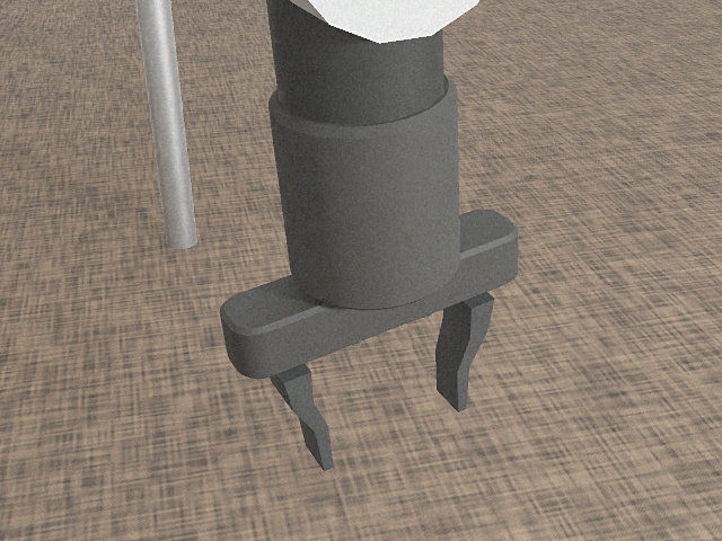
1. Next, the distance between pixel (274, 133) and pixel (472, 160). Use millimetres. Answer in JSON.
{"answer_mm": 718}
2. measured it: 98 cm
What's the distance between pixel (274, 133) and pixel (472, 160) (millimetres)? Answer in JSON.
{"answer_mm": 980}
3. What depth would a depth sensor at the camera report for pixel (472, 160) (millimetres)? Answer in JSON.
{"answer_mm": 1432}
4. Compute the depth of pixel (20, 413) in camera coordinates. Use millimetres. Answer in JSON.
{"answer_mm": 901}
